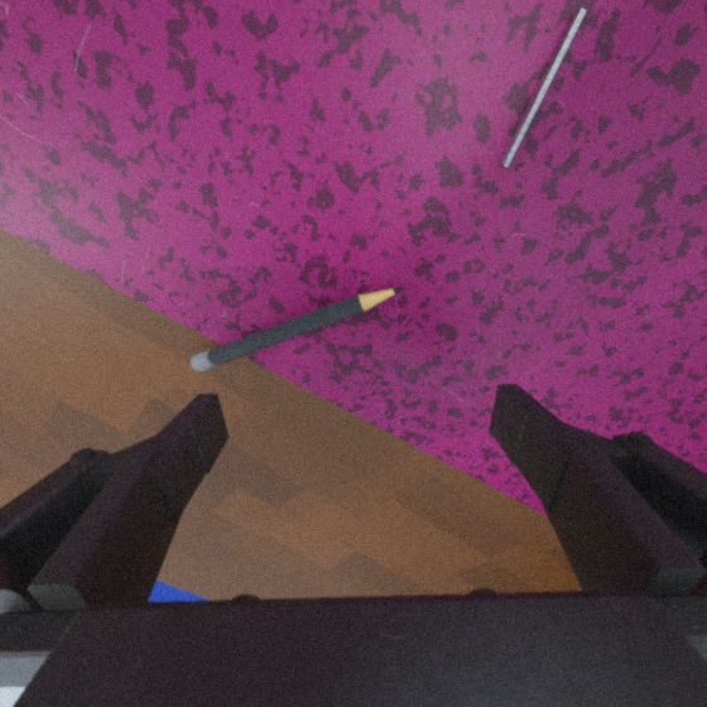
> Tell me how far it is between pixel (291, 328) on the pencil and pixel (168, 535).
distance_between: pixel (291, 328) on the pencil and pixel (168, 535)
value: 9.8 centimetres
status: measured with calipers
9.8 centimetres
